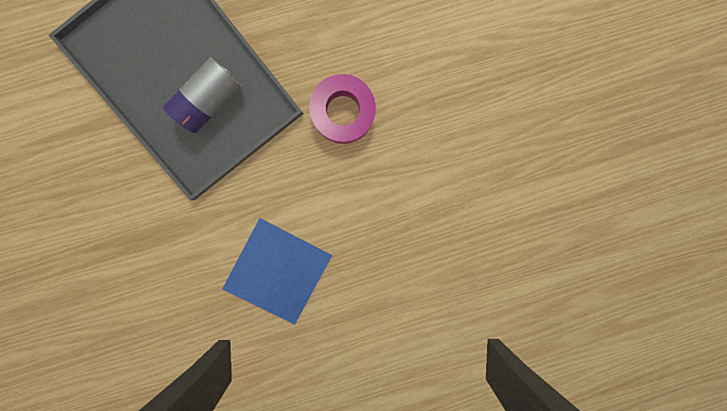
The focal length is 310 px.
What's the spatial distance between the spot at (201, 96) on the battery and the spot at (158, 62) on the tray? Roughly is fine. As the crow flies, the spot at (201, 96) on the battery to the spot at (158, 62) on the tray is 0.07 m.
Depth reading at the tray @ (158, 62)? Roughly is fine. The range from the camera to the tray @ (158, 62) is 0.29 m.
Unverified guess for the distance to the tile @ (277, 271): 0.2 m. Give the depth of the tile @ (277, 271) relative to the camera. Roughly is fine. The range from the camera to the tile @ (277, 271) is 0.31 m.
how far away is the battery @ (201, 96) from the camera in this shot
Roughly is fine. Relative to the camera, the battery @ (201, 96) sits at a depth of 0.26 m.
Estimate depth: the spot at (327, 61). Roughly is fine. Measured from the camera, the spot at (327, 61) is 0.3 m away.
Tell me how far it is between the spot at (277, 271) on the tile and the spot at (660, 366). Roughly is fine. Straight-line distance, the spot at (277, 271) on the tile to the spot at (660, 366): 0.44 m.
